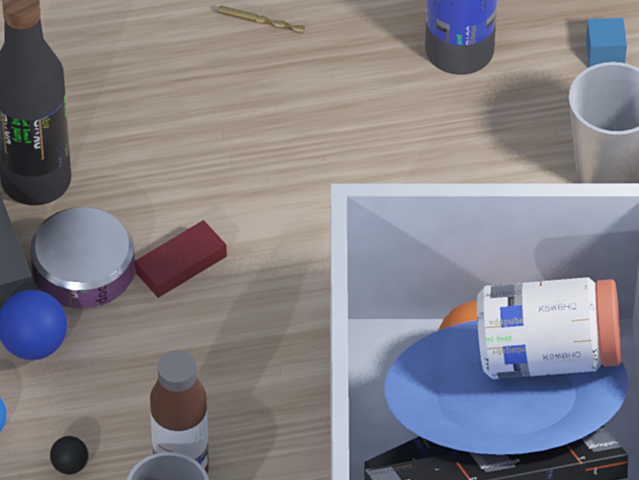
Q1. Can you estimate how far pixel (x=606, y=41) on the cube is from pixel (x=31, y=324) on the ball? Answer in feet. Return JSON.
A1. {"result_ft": 1.9}

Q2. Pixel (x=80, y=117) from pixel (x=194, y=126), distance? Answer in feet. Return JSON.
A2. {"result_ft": 0.3}

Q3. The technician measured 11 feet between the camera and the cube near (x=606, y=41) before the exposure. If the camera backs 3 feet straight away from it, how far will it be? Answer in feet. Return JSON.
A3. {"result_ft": 14}

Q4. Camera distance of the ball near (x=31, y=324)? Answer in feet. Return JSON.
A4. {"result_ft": 10.4}

